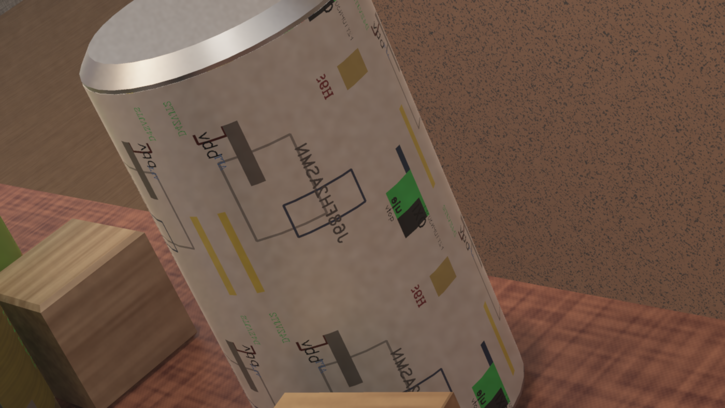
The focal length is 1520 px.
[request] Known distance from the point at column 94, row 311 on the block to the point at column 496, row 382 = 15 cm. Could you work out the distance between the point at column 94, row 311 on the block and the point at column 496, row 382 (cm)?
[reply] 15 cm
